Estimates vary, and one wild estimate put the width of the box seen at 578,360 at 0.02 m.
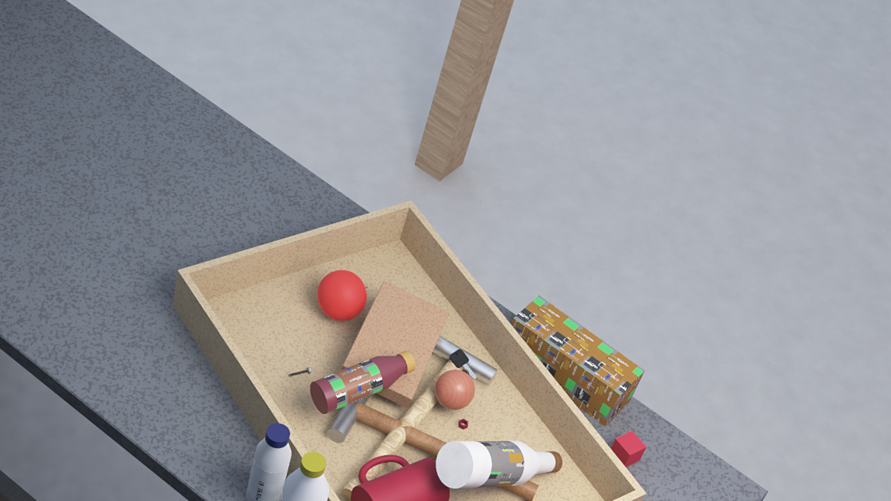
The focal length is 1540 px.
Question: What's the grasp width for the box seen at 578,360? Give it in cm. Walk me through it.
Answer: Depth: about 224.9 cm
Endpoints: (556, 380), (591, 333)
Size in the image = sqrt((591 - 556)^2 + (380 - 333)^2) = 59 px
Actual size = depth * size in the image / focal length = 224.9 * 59 / 1540 = 8.6 cm
